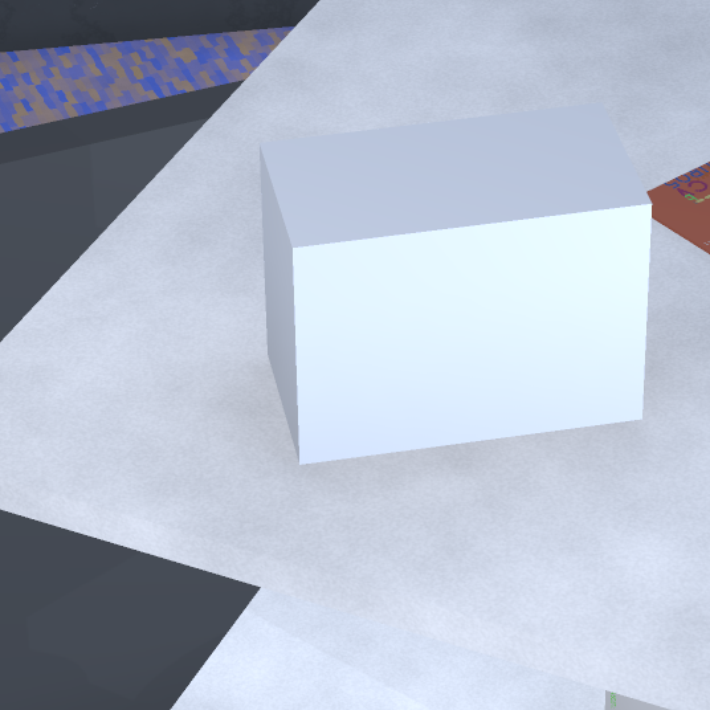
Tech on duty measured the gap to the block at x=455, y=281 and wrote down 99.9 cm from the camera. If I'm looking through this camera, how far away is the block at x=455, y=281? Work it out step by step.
Depth = 99.9 cm (from the question)
No estimate is needed, so the answer is 99.9 cm.
